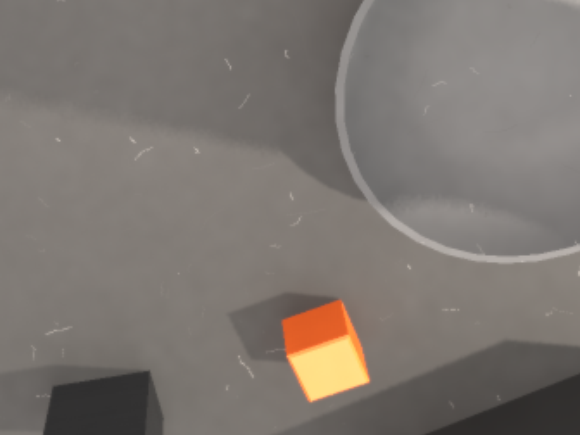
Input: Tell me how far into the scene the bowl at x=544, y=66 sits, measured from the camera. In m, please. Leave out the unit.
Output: 0.354
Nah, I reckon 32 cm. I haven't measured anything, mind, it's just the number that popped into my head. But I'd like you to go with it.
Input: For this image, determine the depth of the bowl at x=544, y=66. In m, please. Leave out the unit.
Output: 0.354
